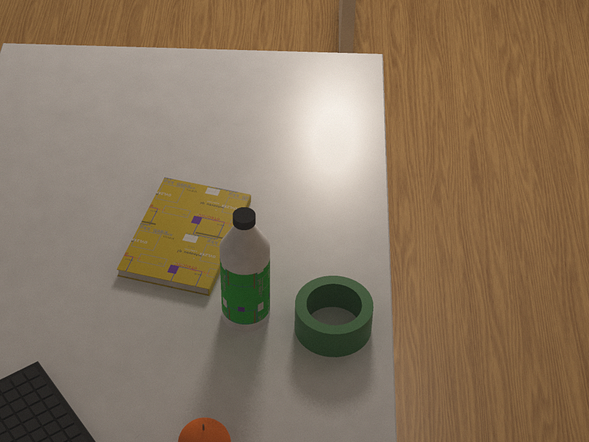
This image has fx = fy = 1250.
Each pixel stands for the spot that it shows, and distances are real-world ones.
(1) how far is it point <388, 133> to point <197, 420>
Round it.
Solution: Approx. 5 ft
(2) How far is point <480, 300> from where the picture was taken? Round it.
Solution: Approx. 9 ft
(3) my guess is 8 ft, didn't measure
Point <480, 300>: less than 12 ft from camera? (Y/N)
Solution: Y
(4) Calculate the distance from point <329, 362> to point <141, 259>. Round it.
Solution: Approx. 1 ft
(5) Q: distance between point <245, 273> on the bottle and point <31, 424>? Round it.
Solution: Approx. 1 ft
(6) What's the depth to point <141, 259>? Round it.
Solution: Approx. 6 ft
